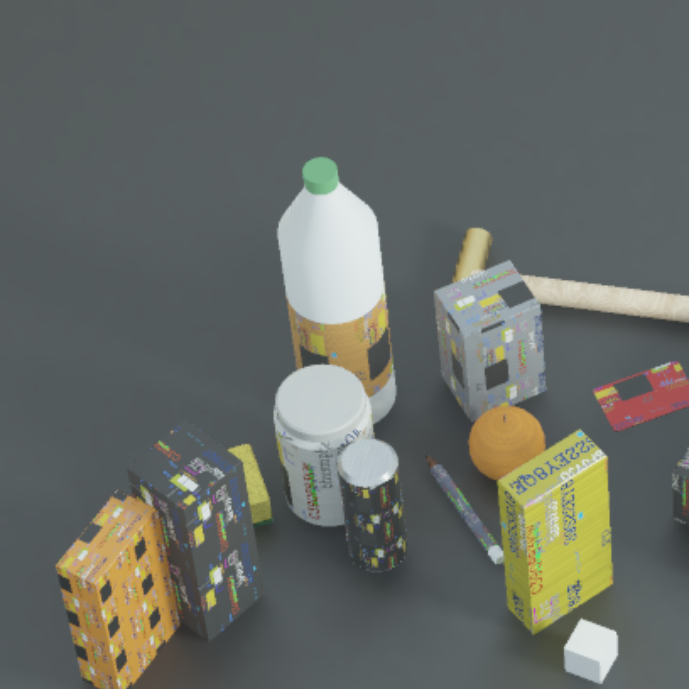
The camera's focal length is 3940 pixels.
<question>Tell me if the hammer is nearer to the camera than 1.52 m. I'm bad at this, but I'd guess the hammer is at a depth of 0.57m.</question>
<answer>No</answer>
